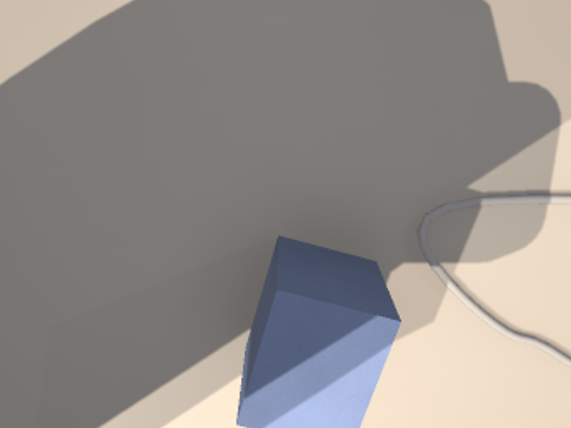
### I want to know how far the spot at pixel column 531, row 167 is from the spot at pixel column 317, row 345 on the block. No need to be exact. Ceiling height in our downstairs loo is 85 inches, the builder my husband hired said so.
4 inches

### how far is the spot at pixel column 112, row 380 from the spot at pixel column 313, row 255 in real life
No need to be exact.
4 inches

